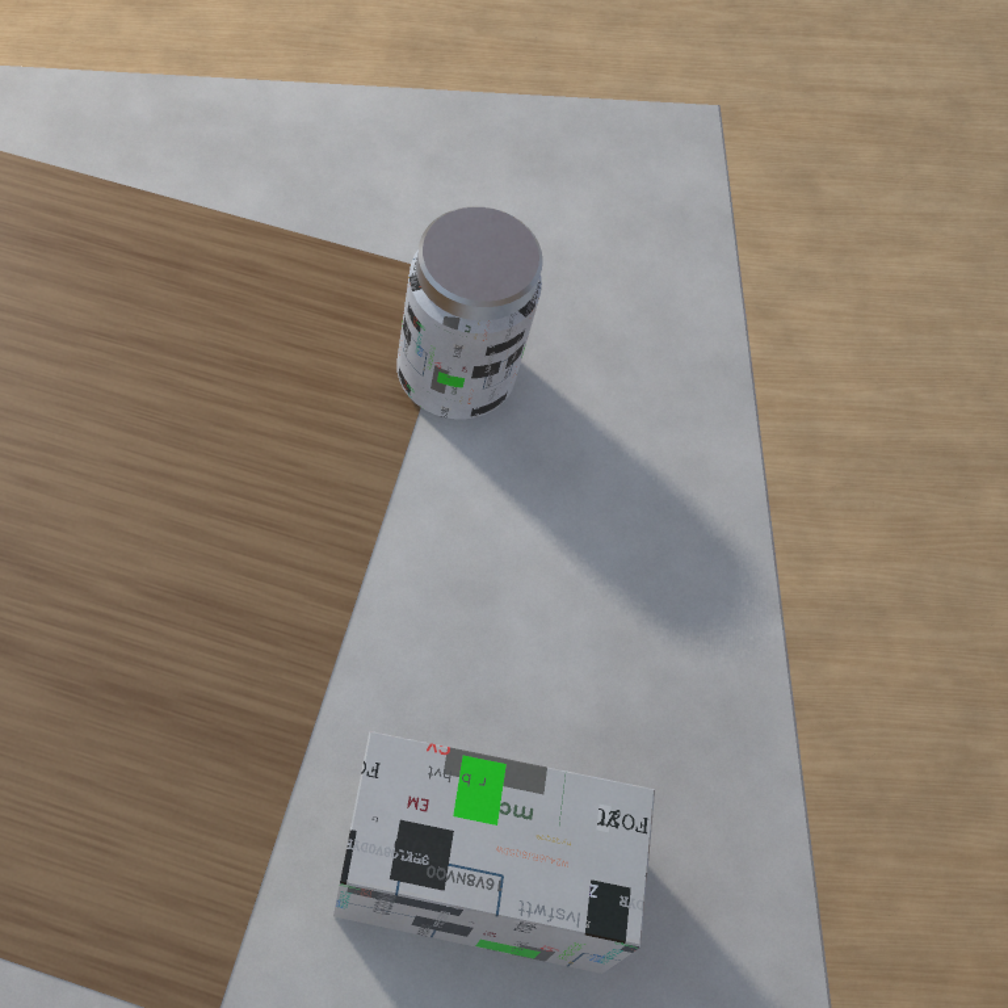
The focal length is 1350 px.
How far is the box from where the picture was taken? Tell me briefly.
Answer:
Roughly 550 millimeters.
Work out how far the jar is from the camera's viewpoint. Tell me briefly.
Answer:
The jar sits about 640 millimeters away.
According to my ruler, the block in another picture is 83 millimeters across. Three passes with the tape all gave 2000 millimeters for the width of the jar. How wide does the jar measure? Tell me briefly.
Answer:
That 2000 millimeters doesn't fit this picture. I'd estimate 62 millimeters.
